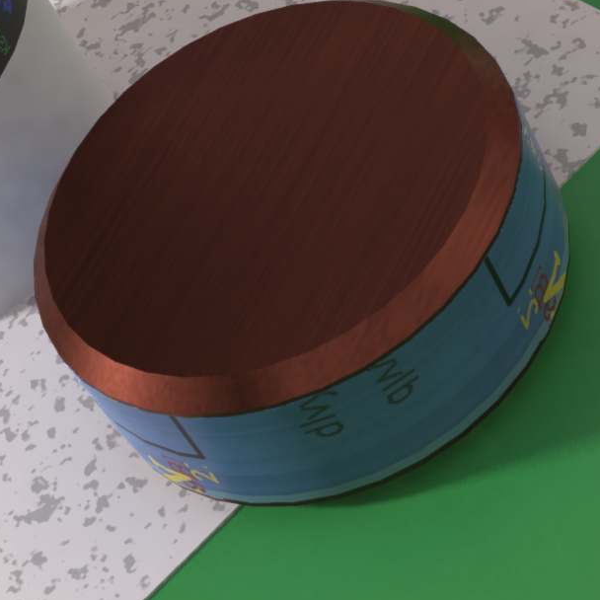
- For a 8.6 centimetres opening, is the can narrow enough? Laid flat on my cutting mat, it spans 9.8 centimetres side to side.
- no
